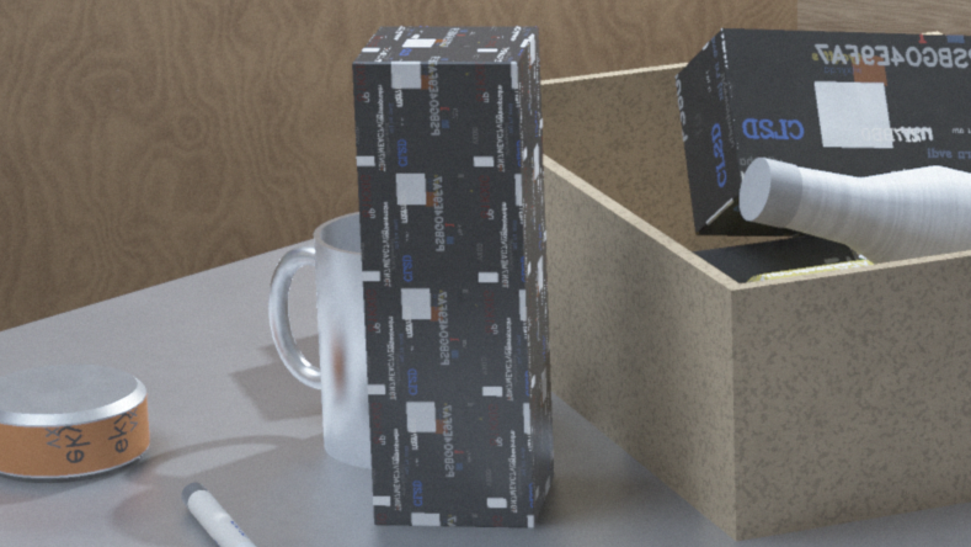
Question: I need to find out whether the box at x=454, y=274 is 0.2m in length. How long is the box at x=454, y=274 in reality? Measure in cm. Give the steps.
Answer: Distance ≈ 179.5 cm
Endpoints: (444, 26), (462, 526)
Size in pixels = √((462 − 444)² + (526 − 26)²) = 500 px
Focal length ≈ 3890 px
Physical size = distance × size in pixels ÷ focal length = 179.5 × 500 ÷ 3890 = 23.1 cm
